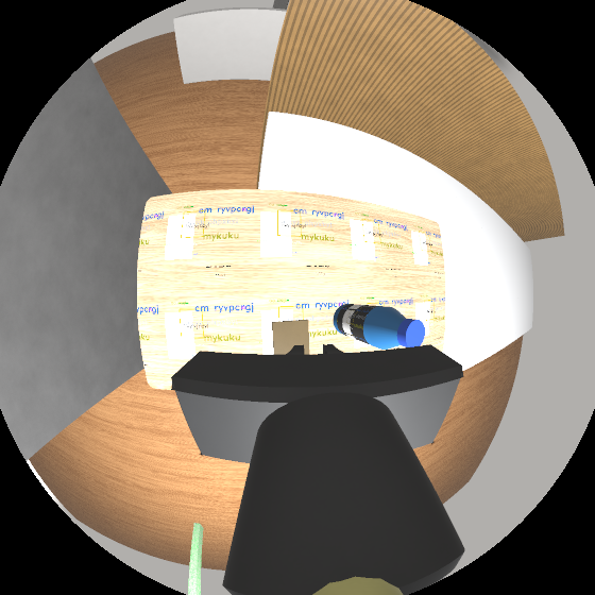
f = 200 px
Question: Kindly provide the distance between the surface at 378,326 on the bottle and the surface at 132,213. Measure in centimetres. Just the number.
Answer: 62

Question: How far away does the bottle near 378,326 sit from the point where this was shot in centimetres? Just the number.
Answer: 20.1

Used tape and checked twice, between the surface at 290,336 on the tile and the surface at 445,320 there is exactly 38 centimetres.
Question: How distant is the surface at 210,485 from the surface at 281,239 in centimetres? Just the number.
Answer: 151.1

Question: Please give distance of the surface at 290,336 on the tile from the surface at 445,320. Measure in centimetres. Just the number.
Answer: 38

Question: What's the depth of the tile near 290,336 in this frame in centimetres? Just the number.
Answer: 28.9

